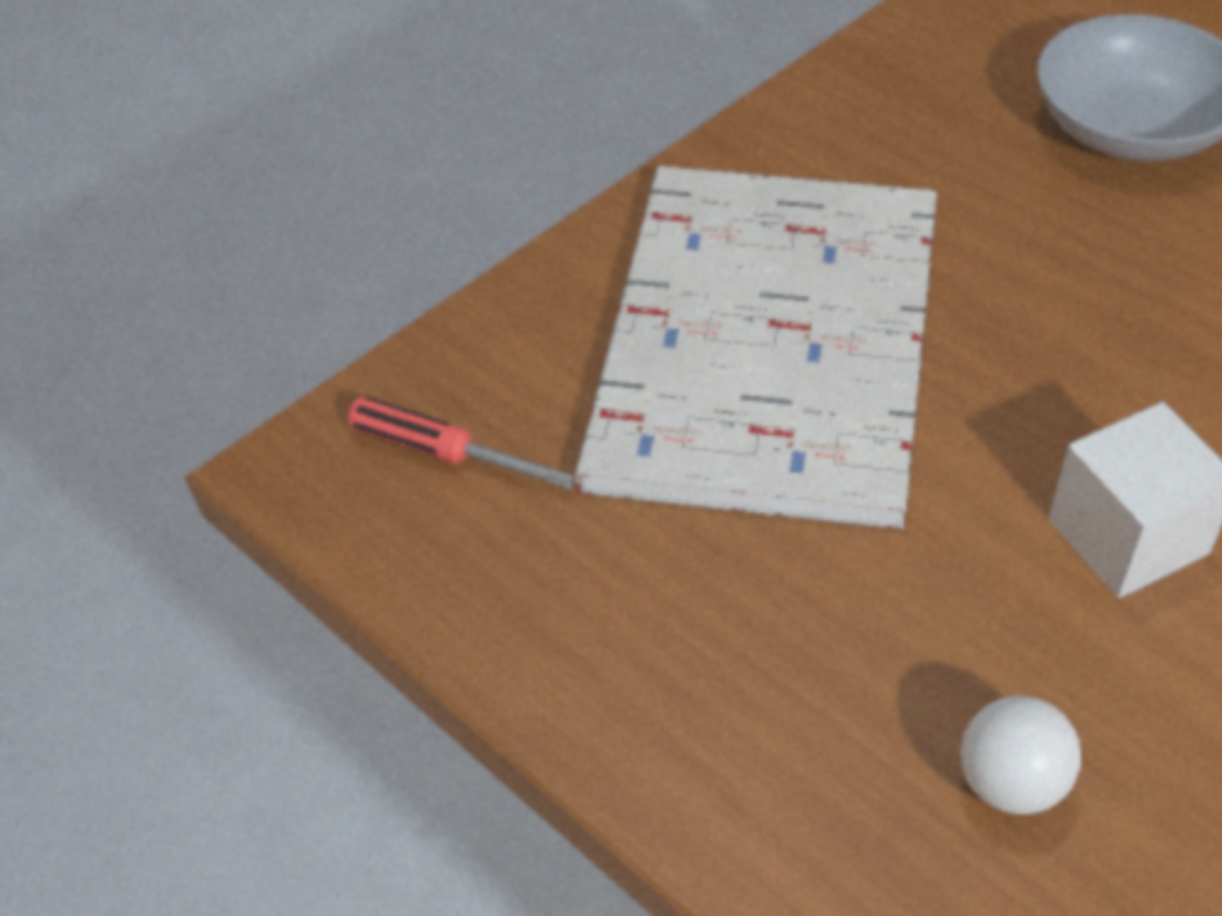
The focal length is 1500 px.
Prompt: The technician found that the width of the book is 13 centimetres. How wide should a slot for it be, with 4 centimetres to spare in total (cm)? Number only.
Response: 17

